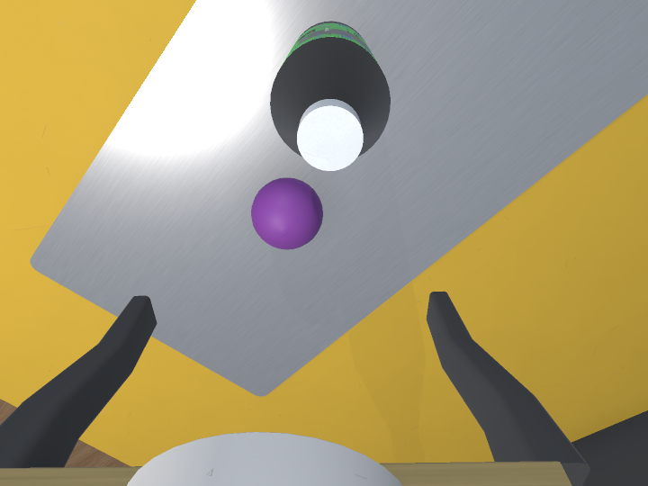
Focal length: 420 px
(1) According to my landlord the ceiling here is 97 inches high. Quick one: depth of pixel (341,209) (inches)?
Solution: 16.9
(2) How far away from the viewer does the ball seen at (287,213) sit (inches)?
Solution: 14.3
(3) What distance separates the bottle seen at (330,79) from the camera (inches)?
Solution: 8.2
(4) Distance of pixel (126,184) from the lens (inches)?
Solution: 16.5
